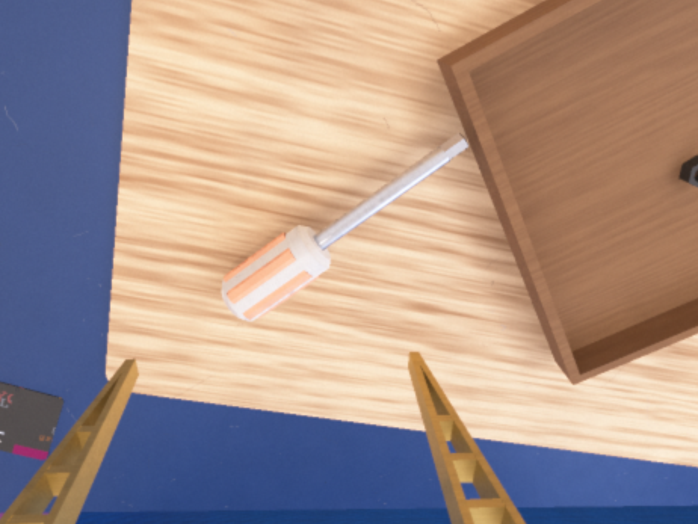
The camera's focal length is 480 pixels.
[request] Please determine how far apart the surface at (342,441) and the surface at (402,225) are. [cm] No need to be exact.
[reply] 15 centimeters
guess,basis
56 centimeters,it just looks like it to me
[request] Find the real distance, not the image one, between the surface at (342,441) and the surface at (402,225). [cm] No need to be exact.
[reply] 15 centimeters
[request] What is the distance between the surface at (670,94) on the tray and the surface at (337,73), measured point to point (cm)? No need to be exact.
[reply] 15 centimeters
